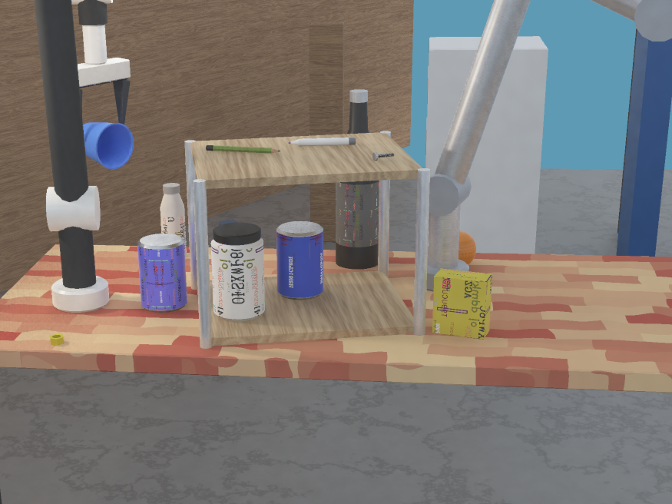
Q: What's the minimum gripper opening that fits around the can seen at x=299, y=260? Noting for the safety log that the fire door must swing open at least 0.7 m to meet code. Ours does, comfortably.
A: 0.07 m
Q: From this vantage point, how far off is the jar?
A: 1.68 m
